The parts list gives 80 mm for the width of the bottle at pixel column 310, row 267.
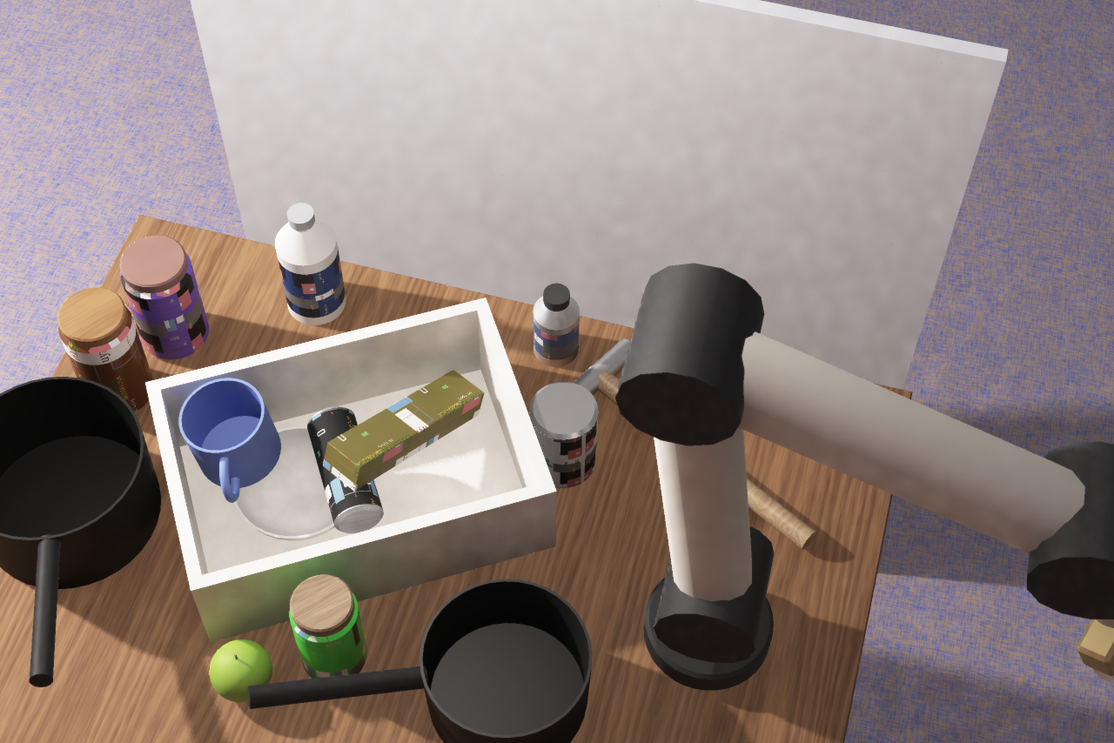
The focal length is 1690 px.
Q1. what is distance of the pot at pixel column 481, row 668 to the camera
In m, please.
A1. About 2.1 m

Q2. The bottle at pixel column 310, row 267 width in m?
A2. 0.08 m

